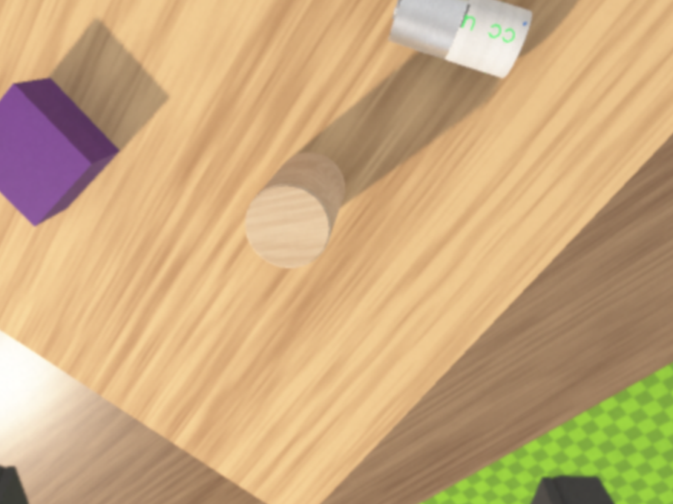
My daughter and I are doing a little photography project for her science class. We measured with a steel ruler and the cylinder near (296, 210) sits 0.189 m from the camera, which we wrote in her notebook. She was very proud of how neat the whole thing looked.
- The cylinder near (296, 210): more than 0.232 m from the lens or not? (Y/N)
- N
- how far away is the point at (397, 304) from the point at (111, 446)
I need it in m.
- 0.15 m
